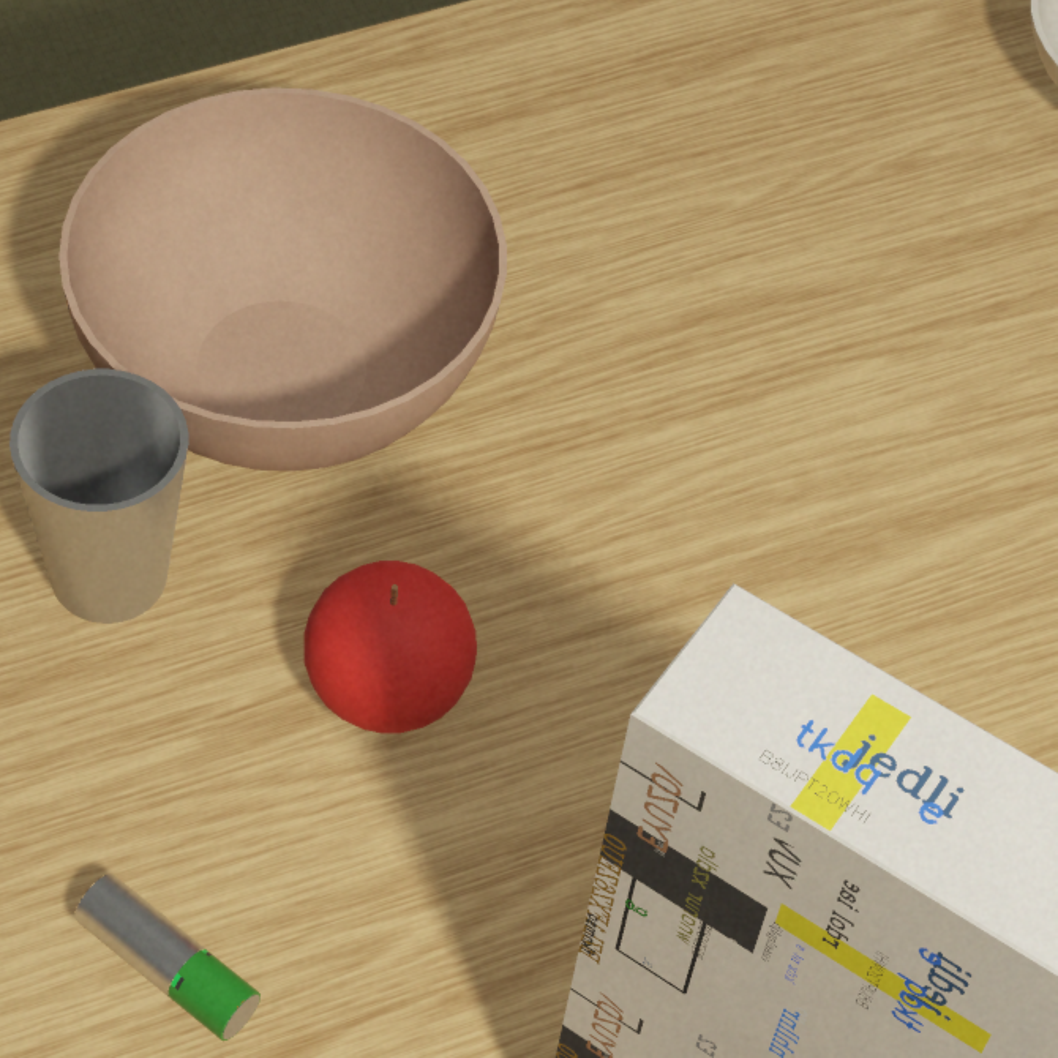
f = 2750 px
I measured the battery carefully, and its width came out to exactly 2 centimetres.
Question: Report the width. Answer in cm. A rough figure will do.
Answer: 2

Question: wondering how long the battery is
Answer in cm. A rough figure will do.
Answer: 7

